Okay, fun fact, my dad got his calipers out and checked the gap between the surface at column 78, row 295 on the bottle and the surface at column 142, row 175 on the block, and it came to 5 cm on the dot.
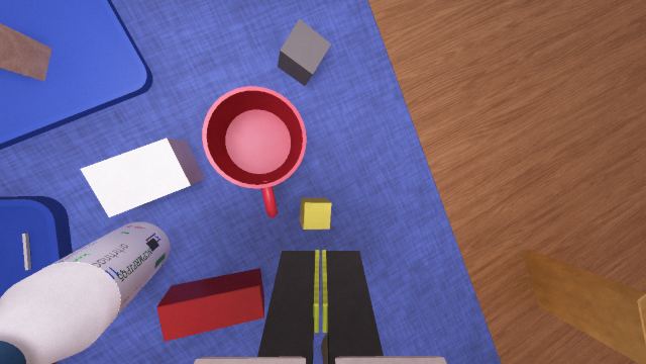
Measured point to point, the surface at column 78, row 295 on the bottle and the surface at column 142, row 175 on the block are 5 cm apart.
